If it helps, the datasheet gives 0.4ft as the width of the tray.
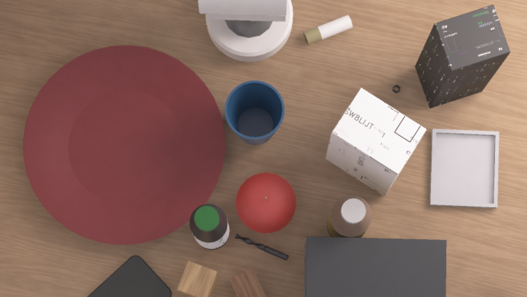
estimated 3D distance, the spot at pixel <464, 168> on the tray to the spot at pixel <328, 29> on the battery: 1.1ft
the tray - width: 0.4ft
